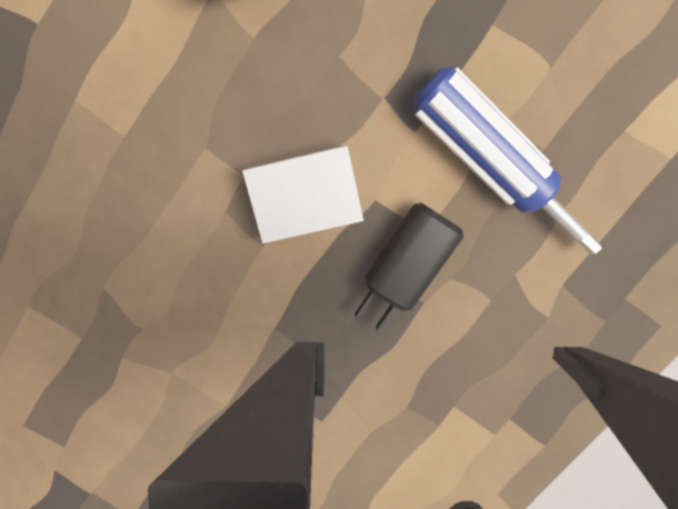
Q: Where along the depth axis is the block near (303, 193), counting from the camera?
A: about 20.6 cm
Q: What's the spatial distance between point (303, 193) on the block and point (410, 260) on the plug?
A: about 5.7 cm
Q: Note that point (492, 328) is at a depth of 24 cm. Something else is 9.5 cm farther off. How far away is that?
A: 33.5 cm
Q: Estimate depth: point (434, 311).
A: about 23.7 cm
